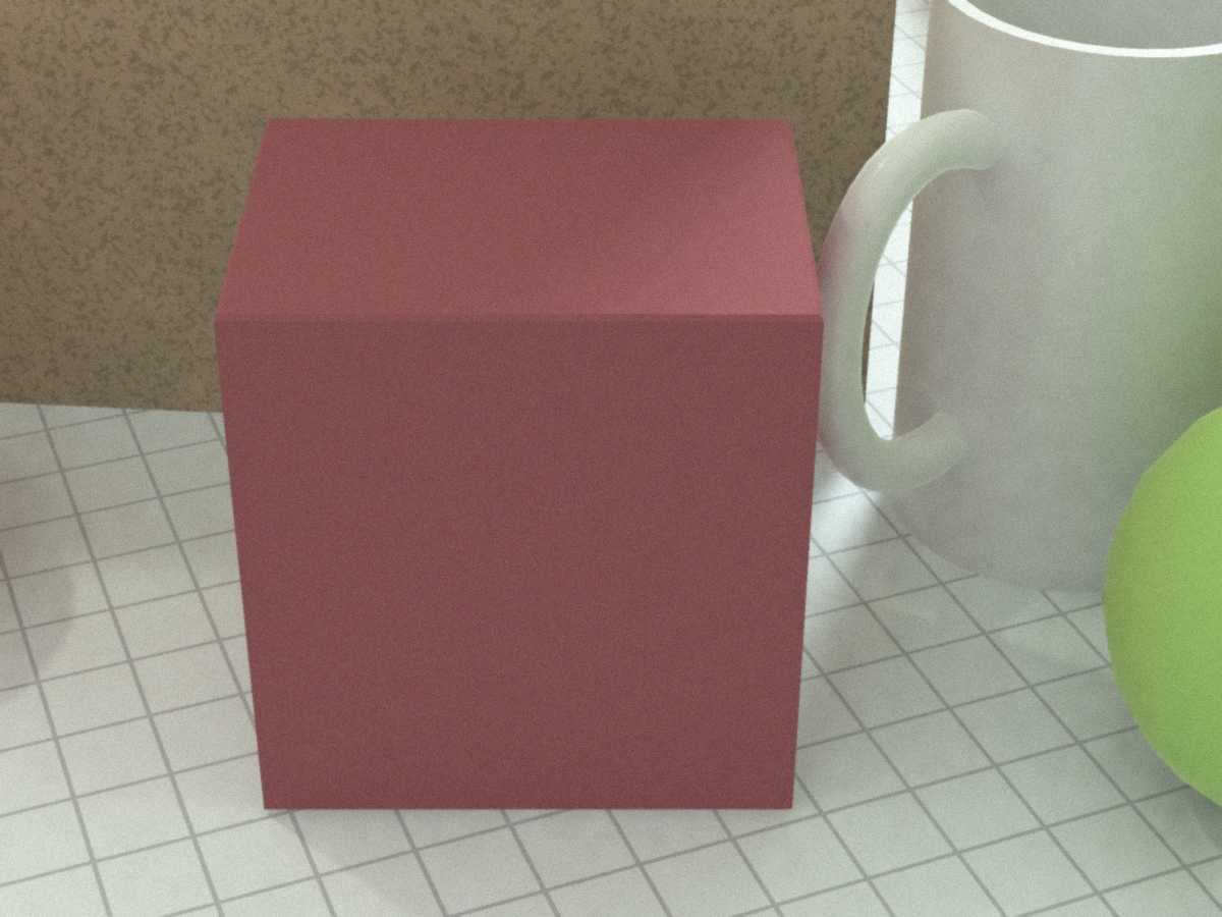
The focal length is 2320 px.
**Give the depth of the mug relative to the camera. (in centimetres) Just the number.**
40.8

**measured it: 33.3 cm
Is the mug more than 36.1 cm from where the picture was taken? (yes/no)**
No

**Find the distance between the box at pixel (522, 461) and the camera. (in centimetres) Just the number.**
28.6

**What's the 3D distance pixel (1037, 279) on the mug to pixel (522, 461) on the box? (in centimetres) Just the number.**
9

